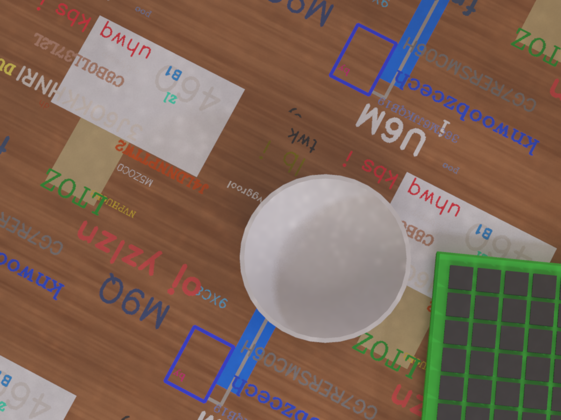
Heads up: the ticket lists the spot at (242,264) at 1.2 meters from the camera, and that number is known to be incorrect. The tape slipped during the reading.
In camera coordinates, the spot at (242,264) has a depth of 1.3 meters.
